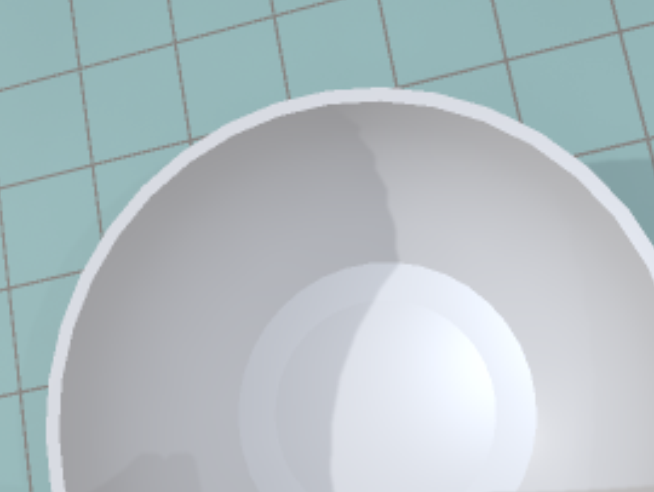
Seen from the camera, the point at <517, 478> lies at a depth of 21 cm.
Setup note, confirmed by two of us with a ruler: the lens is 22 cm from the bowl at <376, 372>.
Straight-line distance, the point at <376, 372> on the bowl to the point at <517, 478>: 3.9 cm.
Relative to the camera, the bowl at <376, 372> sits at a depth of 22 cm.
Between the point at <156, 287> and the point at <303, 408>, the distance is 4.4 cm.
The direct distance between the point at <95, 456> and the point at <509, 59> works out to 13.2 cm.
